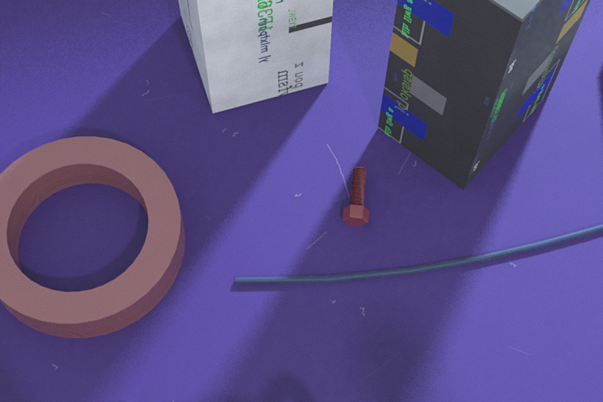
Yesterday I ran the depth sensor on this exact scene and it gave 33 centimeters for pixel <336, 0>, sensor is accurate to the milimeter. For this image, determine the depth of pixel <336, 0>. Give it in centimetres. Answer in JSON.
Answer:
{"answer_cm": 33}
